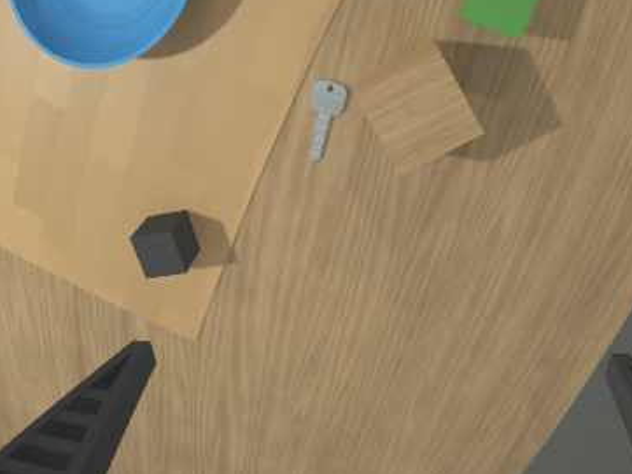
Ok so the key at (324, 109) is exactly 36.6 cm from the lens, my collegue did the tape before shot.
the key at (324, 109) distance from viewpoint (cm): 36.6
